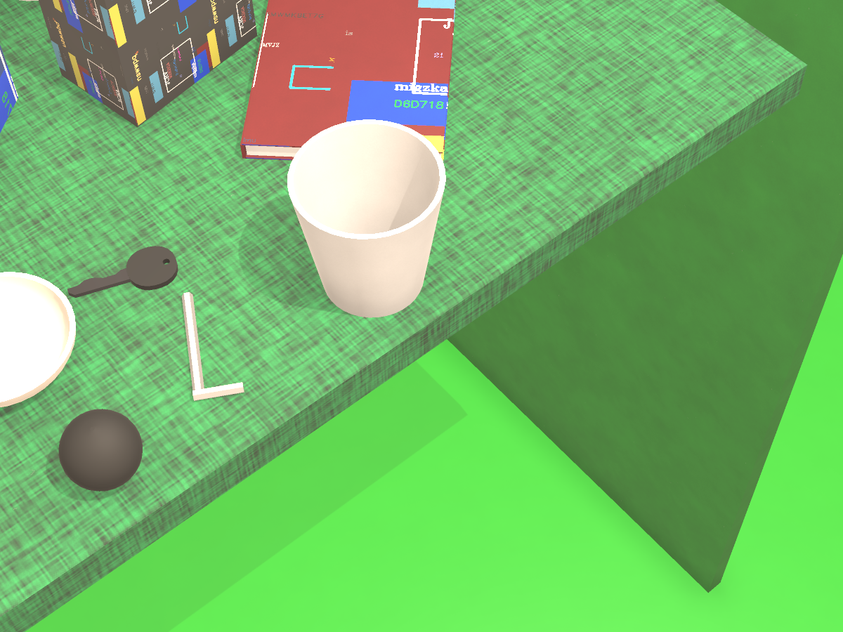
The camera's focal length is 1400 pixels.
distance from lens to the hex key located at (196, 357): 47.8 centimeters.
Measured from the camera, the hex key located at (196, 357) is 47.8 centimeters away.
